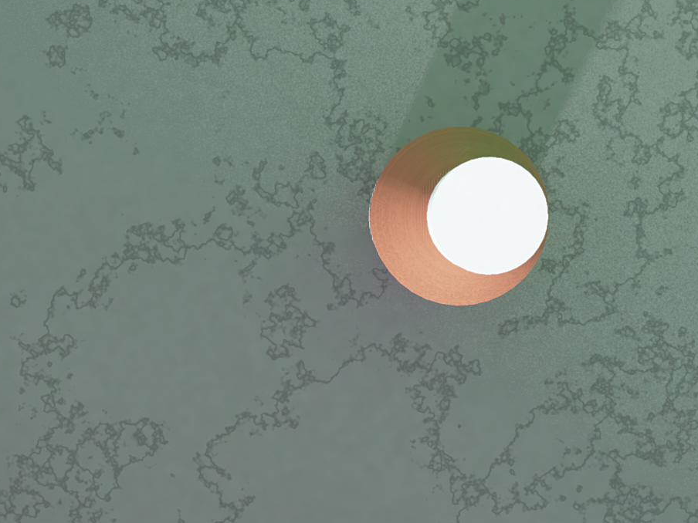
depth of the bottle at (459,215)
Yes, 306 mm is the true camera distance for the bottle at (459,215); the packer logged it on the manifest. Relative to the camera, the bottle at (459,215) sits at a depth of 306 mm.
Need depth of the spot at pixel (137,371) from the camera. In camera coordinates, the spot at pixel (137,371) has a depth of 541 mm.
